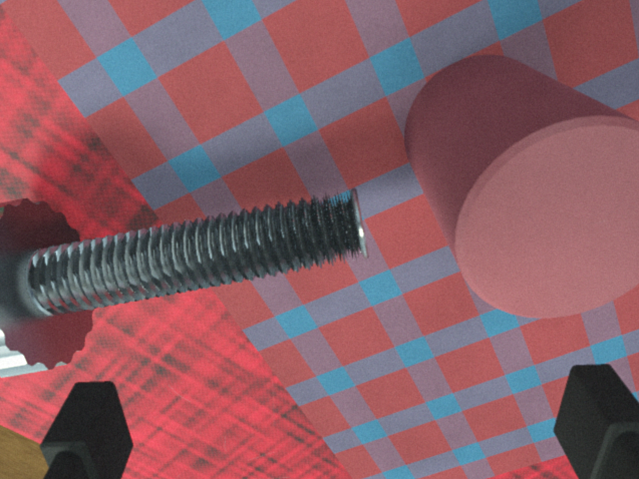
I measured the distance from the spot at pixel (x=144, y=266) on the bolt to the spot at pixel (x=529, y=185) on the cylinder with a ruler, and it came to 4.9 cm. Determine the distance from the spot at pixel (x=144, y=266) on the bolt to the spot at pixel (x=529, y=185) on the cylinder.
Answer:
Based on your figure, 4.9 cm.
